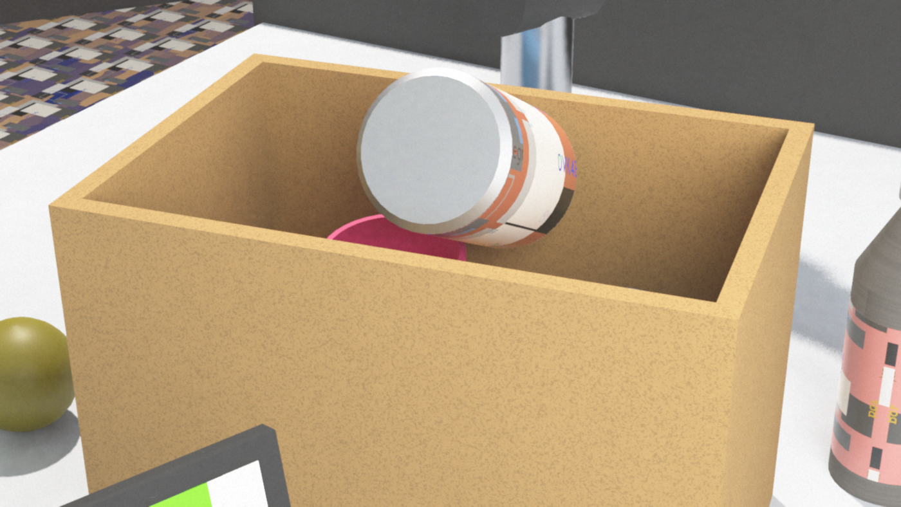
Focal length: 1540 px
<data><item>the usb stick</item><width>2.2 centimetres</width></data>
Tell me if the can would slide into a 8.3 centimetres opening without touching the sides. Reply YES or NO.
YES.
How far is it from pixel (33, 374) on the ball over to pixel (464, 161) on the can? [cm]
32.8
